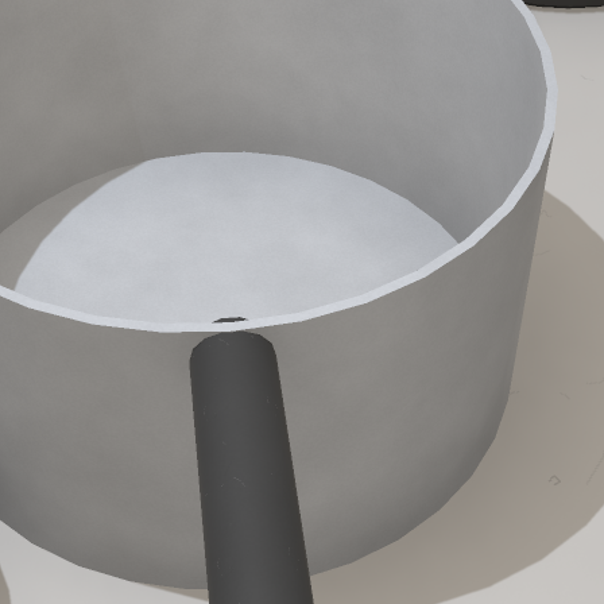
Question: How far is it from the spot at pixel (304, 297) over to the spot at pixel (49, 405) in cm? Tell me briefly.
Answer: roughly 14.8 centimeters

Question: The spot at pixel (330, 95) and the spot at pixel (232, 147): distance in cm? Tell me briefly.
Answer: About 4.7 centimeters.

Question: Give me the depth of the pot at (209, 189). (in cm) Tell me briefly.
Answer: Somewhere near 62.3 centimeters.

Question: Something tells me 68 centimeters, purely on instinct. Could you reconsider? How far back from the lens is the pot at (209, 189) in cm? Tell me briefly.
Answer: Depth: 62.3 centimeters.

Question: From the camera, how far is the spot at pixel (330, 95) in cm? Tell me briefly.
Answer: 60.9 centimeters.

